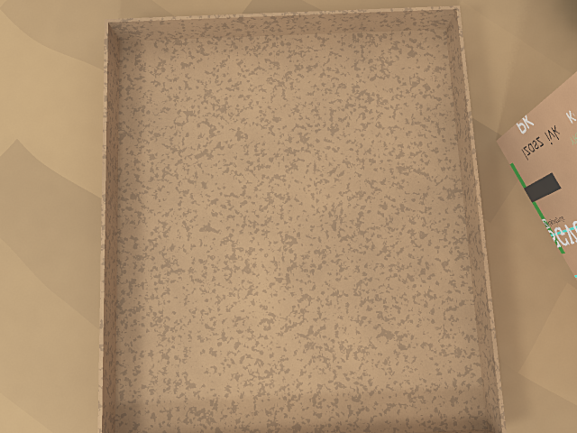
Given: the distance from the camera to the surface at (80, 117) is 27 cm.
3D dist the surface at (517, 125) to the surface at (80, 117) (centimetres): 20
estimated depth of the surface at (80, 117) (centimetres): 27
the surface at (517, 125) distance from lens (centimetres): 24.5
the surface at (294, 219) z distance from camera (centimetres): 25.9
